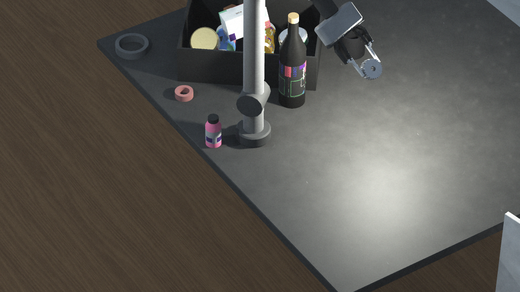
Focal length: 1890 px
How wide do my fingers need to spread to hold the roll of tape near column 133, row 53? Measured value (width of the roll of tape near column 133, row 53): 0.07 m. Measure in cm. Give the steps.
True size = 7.0 cm (your figure)
No estimate is needed, so the answer is 7.0 cm.
